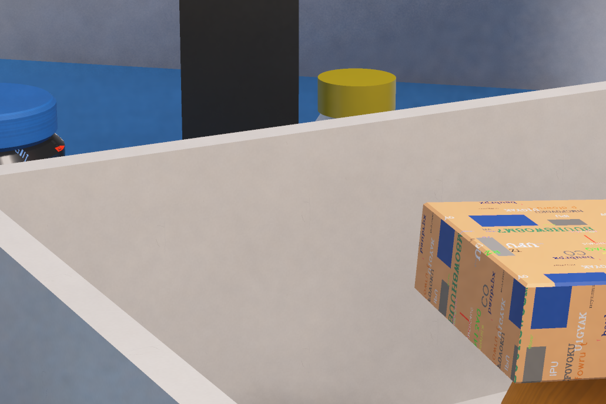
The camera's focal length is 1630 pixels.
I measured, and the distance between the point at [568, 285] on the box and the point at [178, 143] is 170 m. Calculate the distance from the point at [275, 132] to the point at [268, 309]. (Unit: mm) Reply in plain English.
~63 millimetres
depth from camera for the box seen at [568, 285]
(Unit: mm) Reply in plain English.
About 429 millimetres from the camera.
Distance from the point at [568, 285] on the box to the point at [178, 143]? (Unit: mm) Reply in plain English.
About 169 millimetres, going by the photo. Is 170 m a typo?
